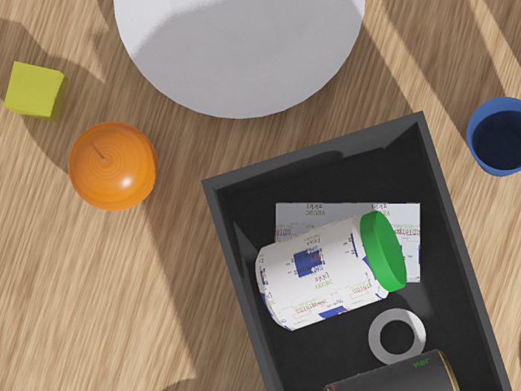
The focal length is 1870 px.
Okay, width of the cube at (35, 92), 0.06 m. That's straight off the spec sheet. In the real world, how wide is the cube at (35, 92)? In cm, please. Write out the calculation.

Physical size = 6.0 cm (from the question)
No estimate is needed, so the answer is 6.0 cm.
